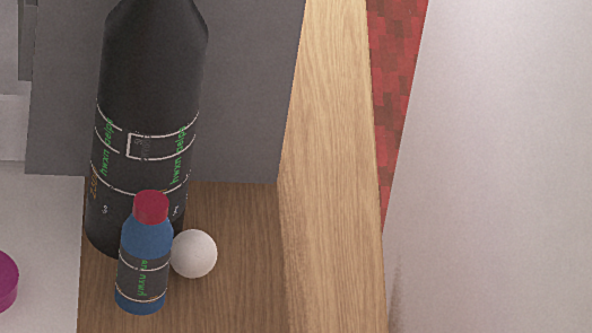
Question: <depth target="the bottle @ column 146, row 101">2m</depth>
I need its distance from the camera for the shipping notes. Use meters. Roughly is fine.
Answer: 2m.

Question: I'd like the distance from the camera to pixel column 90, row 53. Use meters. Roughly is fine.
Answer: Roughly 2.1m.

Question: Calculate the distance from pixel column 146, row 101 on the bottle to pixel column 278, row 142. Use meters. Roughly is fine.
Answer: Roughly 0.2m.

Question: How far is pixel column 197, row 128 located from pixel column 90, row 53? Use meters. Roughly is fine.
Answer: Roughly 0.1m.

